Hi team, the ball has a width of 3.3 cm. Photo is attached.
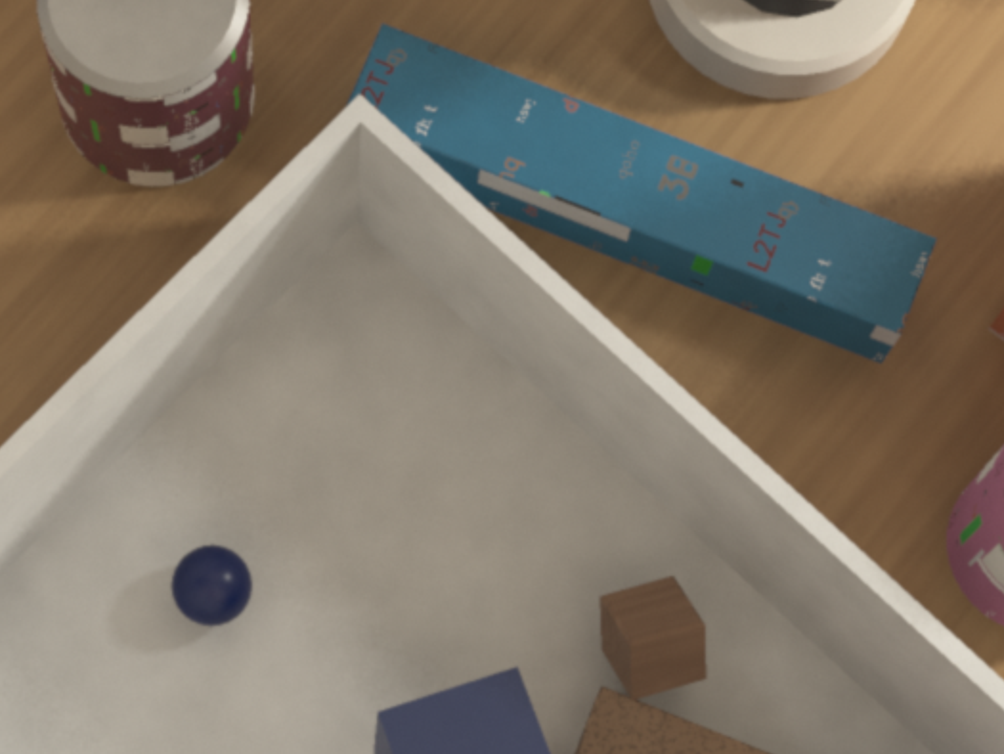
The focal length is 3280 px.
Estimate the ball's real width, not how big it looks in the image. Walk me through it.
Real size ≈ 3.3 cm (as stated)
There's nothing to calculate: the width is 3.3 cm.
